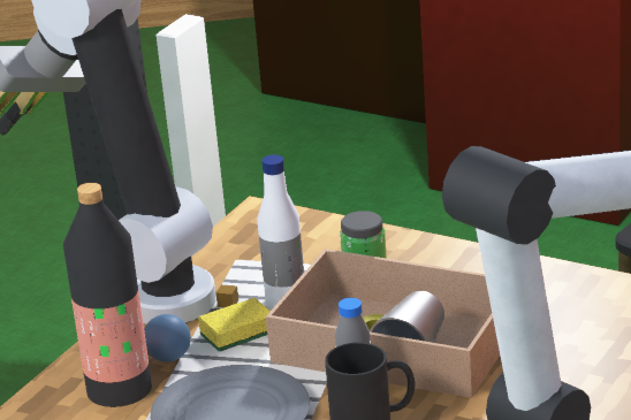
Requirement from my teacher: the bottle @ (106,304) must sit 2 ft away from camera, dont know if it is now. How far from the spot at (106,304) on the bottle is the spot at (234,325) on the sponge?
0.8 ft

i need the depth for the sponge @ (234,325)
9.4 ft

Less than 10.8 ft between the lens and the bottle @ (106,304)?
yes

